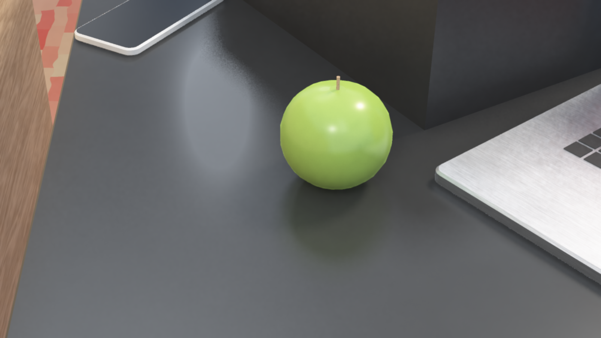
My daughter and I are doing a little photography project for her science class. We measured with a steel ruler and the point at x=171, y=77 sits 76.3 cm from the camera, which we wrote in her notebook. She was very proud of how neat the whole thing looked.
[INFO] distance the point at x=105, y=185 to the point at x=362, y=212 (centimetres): 17.7
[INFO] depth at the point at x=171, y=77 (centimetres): 76.3
